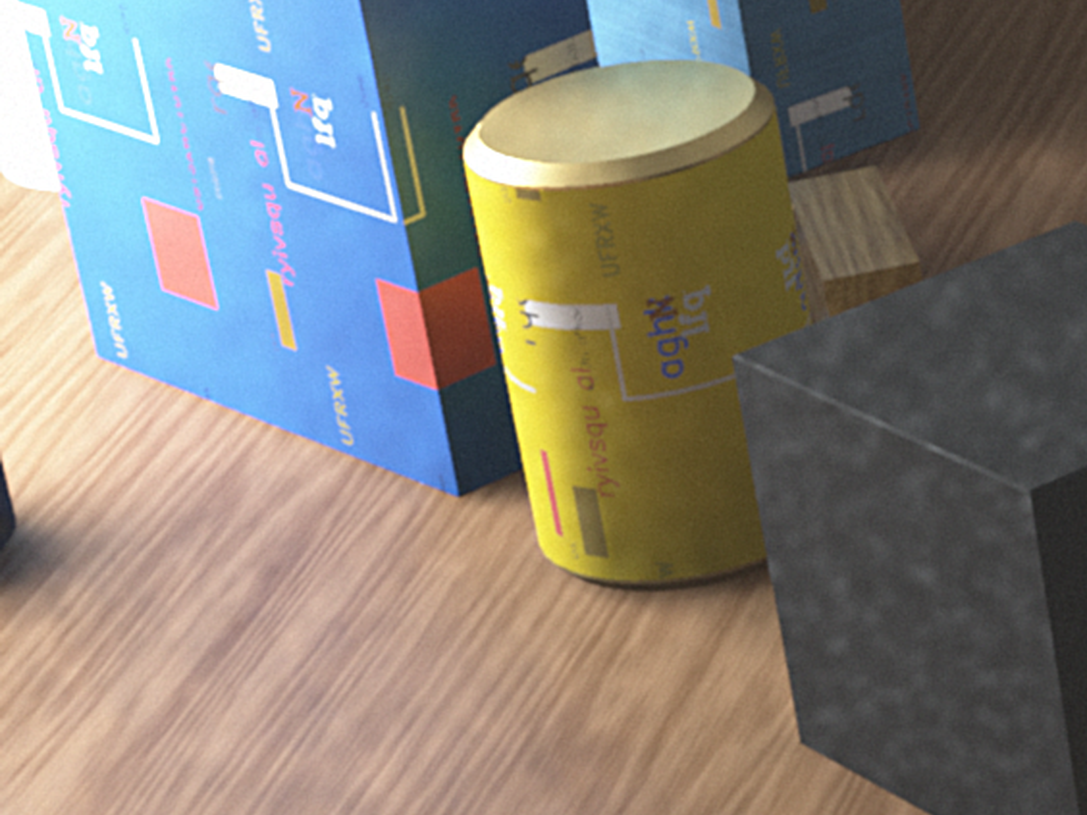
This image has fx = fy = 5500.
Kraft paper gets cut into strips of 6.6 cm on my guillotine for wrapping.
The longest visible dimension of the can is 13 cm.
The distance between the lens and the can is 127 cm.
